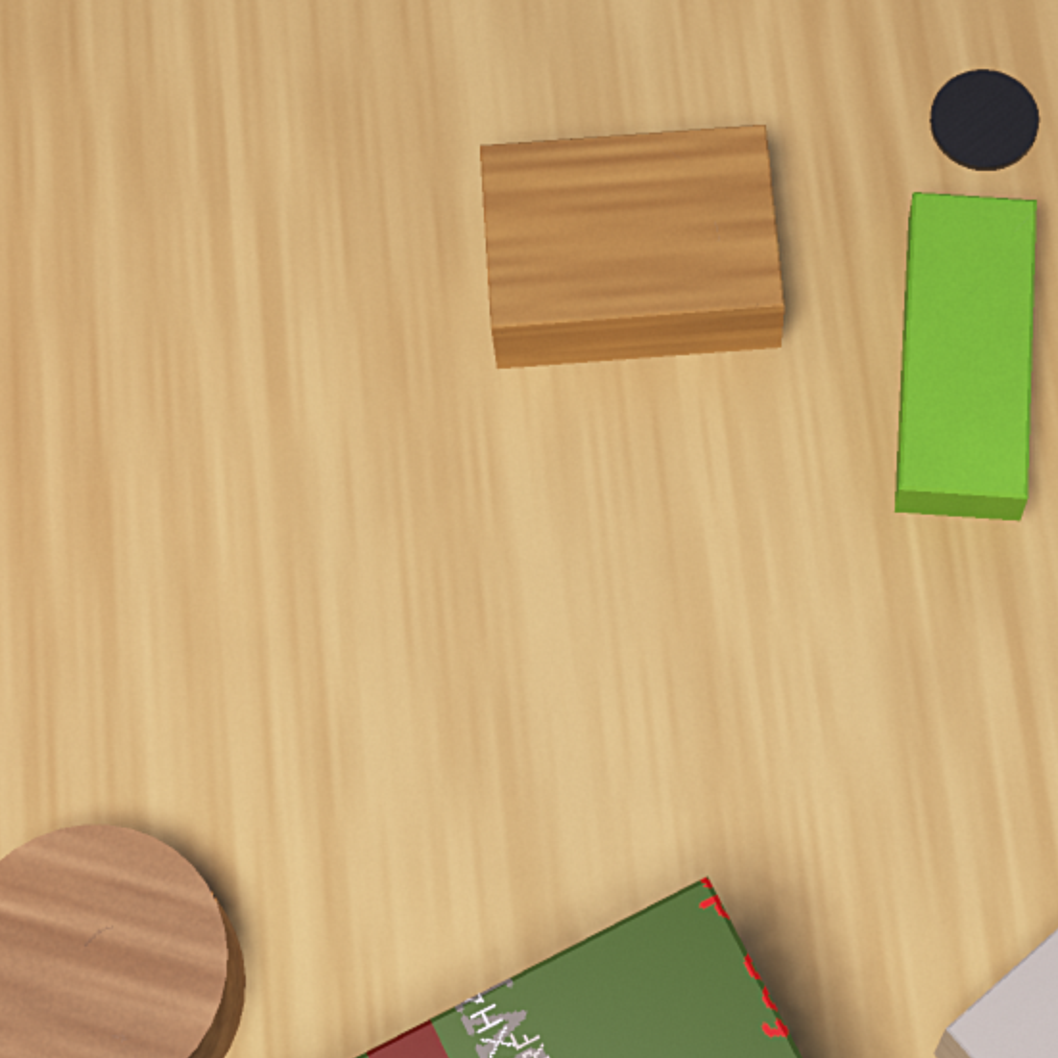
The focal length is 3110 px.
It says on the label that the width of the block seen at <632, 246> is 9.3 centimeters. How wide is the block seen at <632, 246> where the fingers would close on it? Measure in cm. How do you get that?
True size = 9.3 cm (given)
So the width is 9.3 cm.
